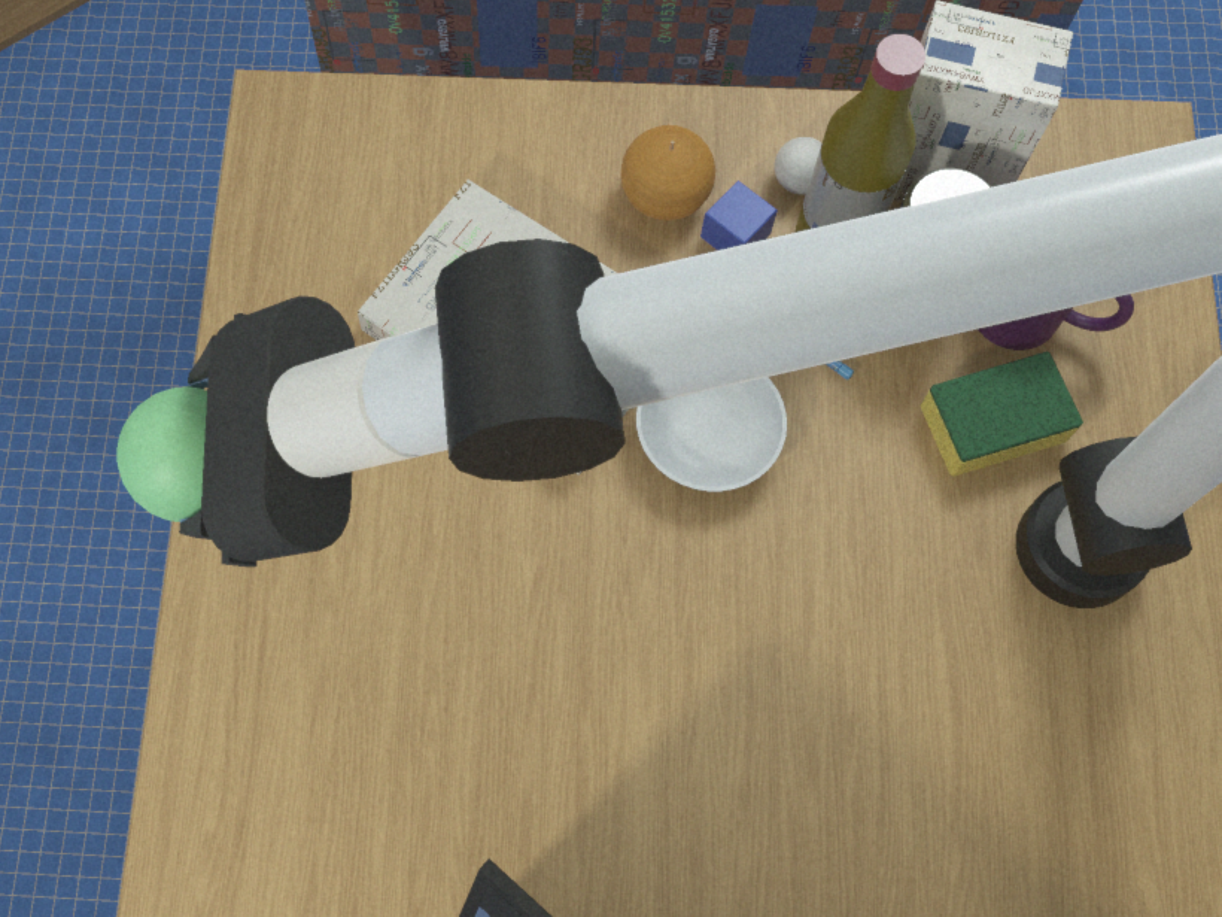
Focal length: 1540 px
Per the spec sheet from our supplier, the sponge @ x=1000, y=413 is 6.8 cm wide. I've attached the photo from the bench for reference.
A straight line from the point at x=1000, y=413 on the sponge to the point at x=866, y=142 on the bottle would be 22.7 cm long.
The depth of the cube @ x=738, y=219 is 118.7 cm.
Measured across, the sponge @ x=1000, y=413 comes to 6.8 cm.
